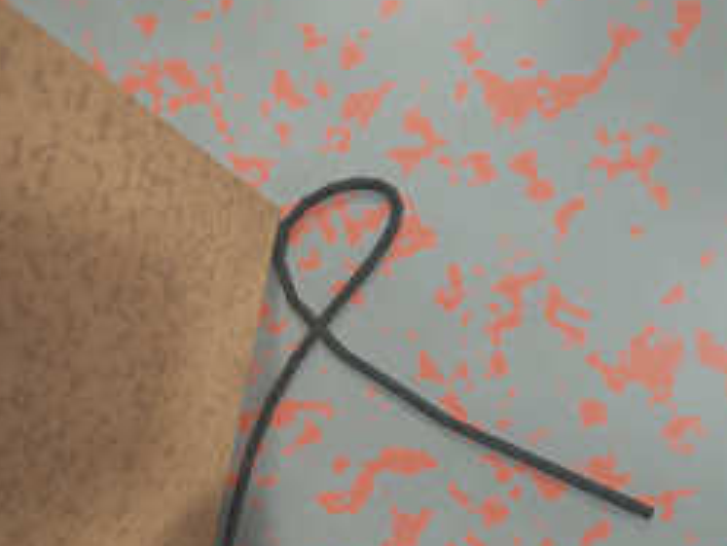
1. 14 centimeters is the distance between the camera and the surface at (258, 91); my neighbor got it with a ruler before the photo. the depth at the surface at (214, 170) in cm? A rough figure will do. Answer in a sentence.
The camera sees the surface at (214, 170) at a depth of 10 centimeters.
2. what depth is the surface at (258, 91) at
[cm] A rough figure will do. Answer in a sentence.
Seen from the camera, the surface at (258, 91) lies at a depth of 14 centimeters.
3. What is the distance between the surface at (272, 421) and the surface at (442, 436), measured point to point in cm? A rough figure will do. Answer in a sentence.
Going straight from the surface at (272, 421) to the surface at (442, 436) covers 4 centimeters.
